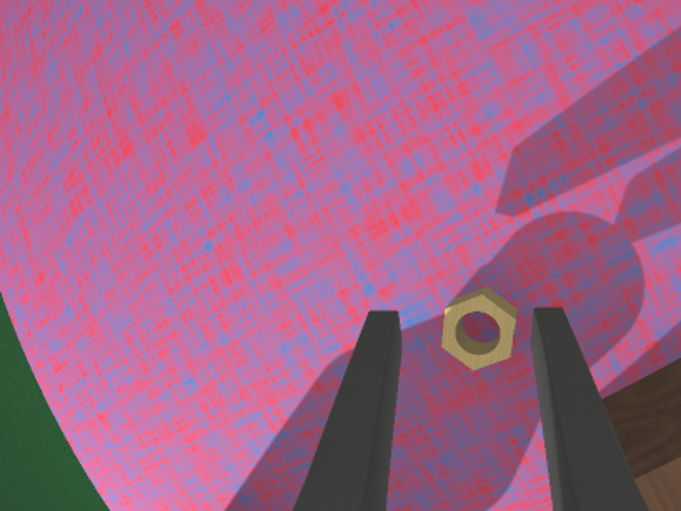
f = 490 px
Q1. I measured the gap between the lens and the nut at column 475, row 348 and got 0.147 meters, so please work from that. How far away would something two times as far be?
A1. 0.294 meters

